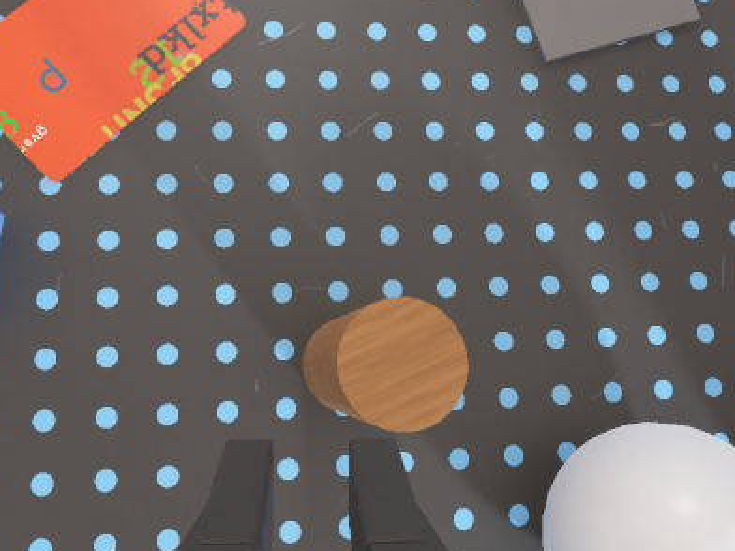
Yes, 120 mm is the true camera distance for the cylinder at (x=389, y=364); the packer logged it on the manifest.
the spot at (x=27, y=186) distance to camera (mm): 161
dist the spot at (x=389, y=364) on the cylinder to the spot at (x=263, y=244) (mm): 63
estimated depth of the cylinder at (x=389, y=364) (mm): 120
